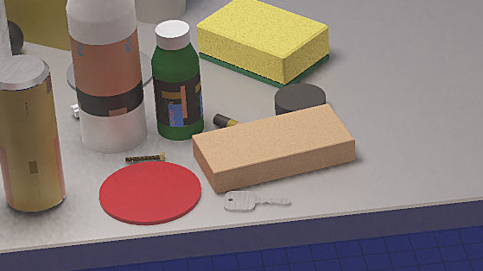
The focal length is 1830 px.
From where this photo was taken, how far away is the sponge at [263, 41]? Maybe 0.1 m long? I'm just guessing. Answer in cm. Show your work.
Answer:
Actual size ≈ 12.1 cm
Endpoints: (202, 21), (322, 63)
Size in the image = sqrt((322 - 202)^2 + (63 - 21)^2) = 127 px
Distance = focal length * actual size / size in the image = 1830 * 12.1 / 127 = 174.4 cm
